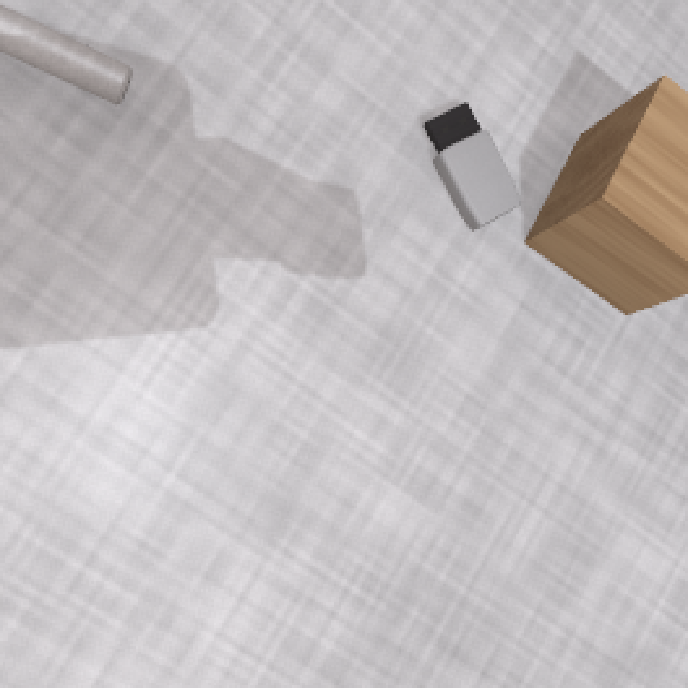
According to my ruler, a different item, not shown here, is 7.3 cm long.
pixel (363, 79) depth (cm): 26.6
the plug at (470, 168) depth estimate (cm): 26.3
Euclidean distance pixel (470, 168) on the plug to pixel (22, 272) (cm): 12.2
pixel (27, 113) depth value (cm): 23.5
